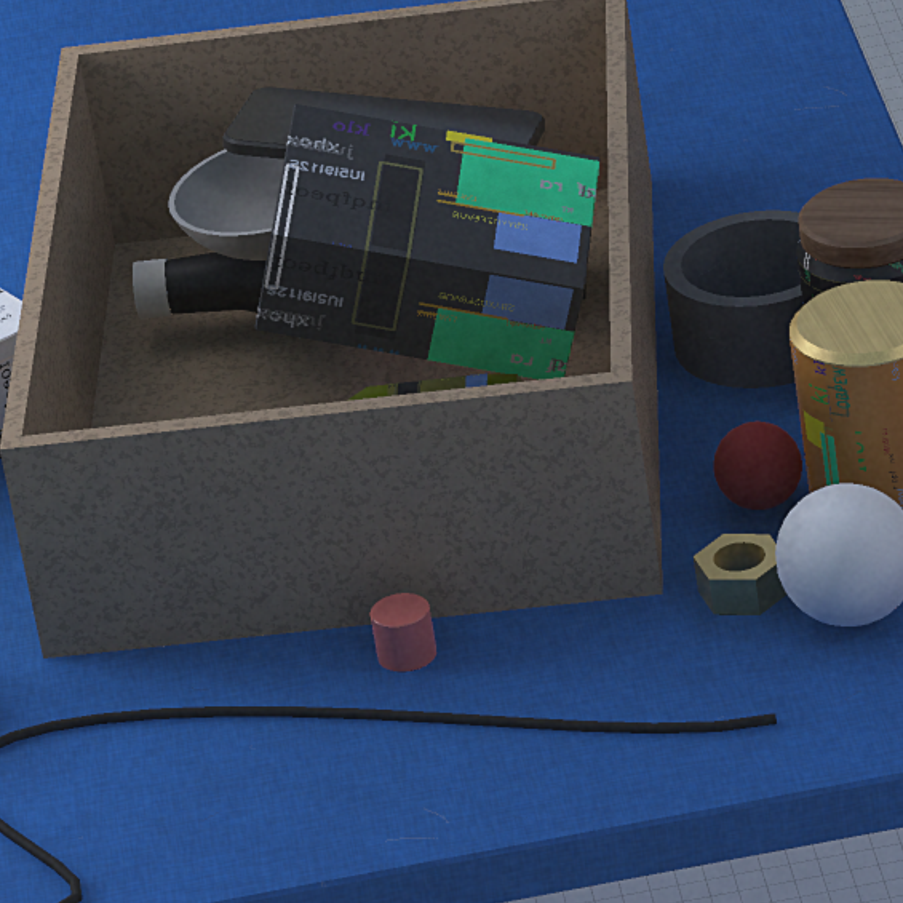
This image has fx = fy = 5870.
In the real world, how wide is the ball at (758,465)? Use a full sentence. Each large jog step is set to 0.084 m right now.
Edge to edge, the ball at (758,465) spans 0.04 m.
